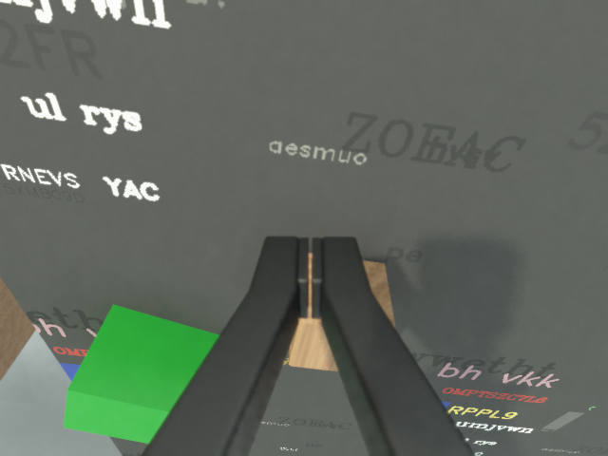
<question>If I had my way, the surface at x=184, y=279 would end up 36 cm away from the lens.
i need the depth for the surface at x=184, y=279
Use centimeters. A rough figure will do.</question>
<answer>18</answer>
